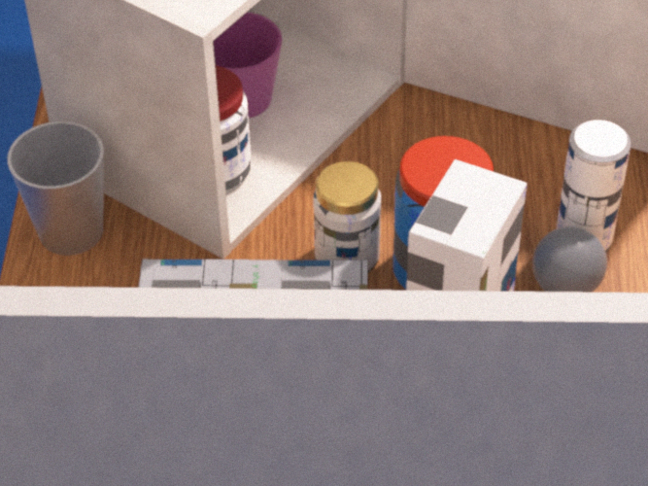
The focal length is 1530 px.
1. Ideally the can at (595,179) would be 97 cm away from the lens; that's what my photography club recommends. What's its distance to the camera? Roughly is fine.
The can at (595,179) sits 136 cm from the camera.
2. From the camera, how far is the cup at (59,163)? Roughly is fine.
Along the camera's viewing axis, the cup at (59,163) is 145 cm out.
